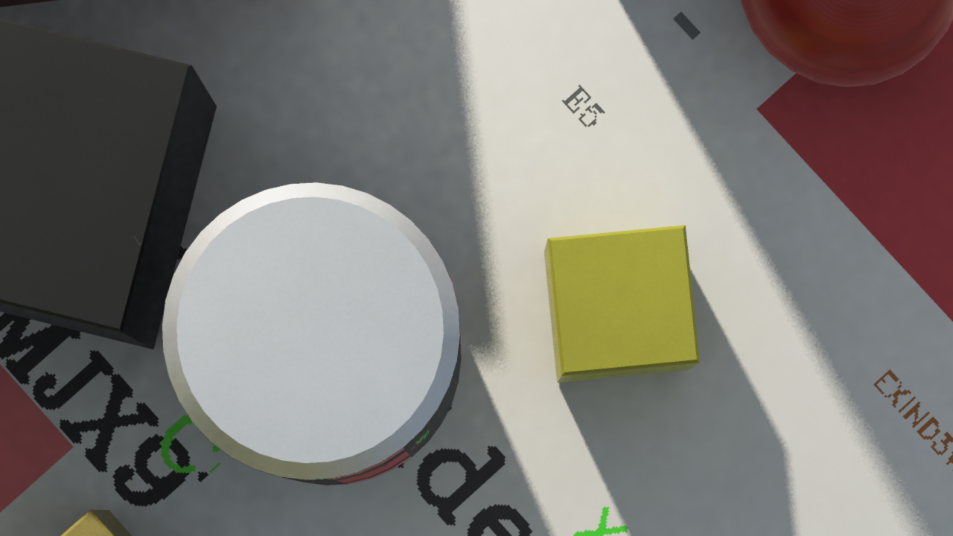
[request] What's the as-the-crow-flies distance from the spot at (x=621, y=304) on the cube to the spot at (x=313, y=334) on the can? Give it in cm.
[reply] 10.8
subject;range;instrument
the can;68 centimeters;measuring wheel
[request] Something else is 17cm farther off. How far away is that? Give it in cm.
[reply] 85
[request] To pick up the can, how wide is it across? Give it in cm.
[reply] 7.7
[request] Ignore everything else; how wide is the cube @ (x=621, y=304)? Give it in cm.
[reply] 4.1
